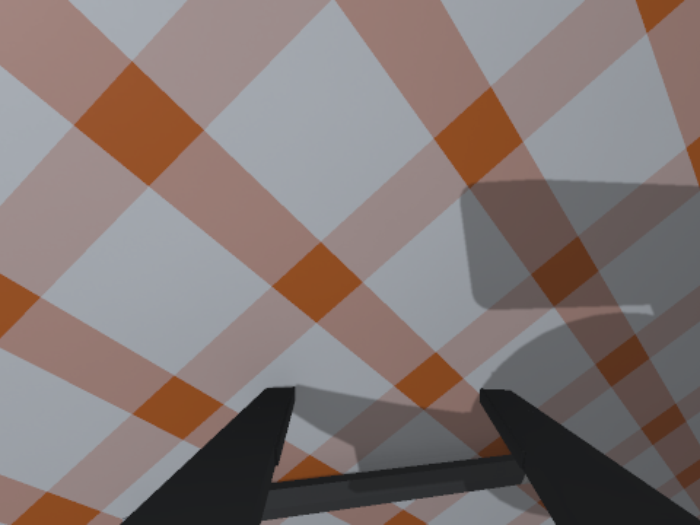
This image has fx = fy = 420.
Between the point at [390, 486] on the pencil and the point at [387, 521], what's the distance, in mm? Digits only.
31
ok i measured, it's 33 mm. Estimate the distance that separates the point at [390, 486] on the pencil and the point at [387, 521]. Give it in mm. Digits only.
33
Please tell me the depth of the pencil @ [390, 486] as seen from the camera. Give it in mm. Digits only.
135
